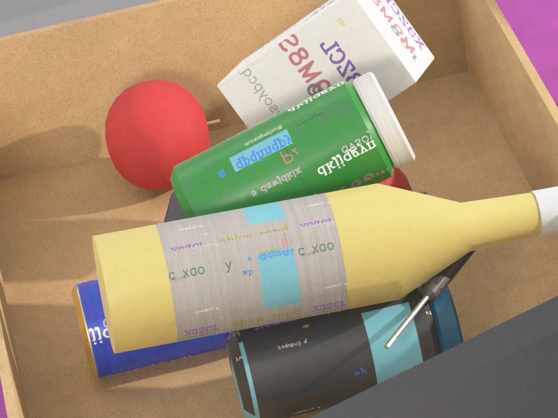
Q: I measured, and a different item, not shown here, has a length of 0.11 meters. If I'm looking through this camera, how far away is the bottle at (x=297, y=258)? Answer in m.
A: 1.72
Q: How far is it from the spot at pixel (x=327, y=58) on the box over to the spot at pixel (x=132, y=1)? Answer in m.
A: 2.07
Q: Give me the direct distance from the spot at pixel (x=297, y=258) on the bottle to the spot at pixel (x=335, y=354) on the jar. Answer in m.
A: 0.08
